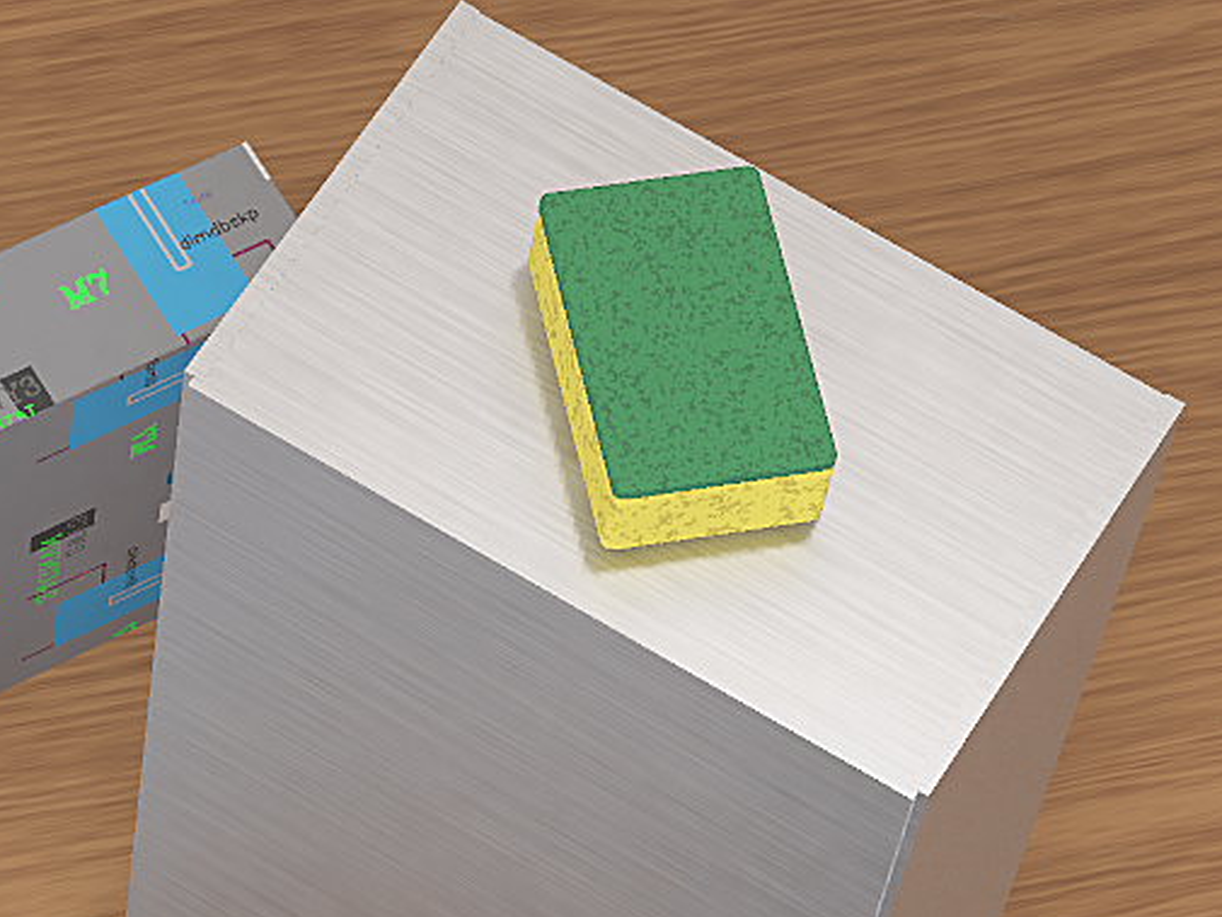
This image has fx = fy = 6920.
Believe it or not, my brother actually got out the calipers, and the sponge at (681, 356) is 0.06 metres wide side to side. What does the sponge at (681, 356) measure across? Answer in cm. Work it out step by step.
True size ≈ 6.0 cm (as stated)
So the width is 6.0 cm.
